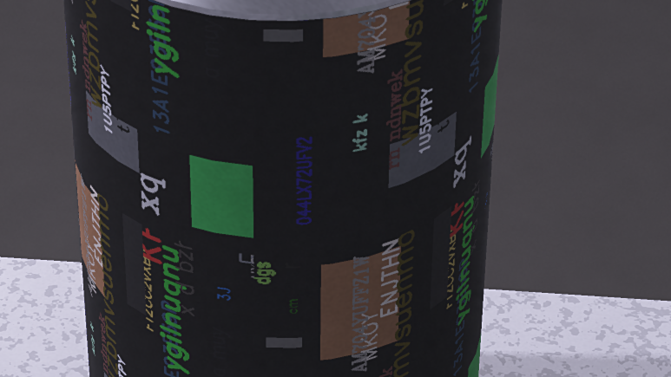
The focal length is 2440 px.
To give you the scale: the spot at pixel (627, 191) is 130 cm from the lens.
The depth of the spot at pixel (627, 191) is 130 cm.
